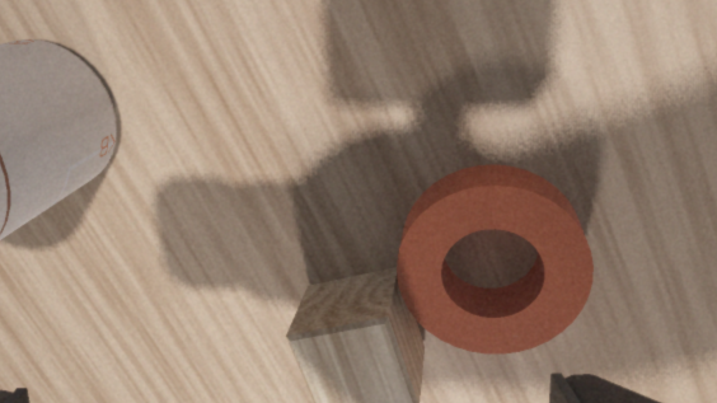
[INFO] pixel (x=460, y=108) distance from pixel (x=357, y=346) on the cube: 3 in
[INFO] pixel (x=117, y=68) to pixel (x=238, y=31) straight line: 2 in
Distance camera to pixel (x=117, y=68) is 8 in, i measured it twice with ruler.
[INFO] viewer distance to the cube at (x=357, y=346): 7 in
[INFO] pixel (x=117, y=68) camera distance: 8 in
